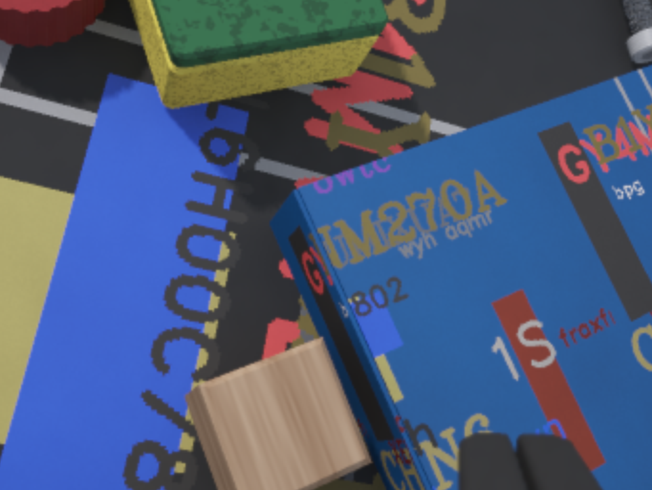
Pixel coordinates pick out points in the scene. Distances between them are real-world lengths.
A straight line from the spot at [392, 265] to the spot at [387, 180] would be 0.02 m long.
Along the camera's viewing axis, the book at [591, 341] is 0.19 m out.
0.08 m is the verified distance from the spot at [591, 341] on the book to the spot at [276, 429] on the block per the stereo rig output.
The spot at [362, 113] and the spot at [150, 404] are 0.09 m apart.
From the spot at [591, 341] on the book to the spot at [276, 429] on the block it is 0.08 m.
